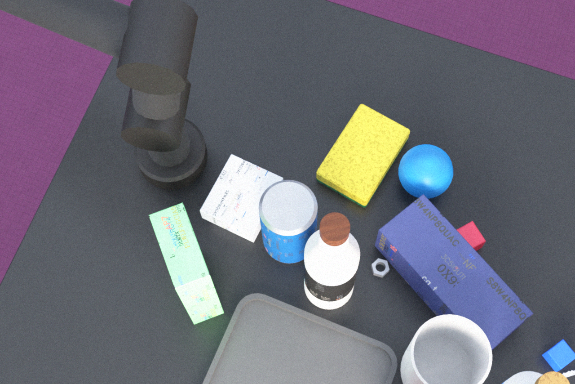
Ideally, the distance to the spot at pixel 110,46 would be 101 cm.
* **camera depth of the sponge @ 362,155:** 114.8 cm.
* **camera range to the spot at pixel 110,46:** 90 cm.
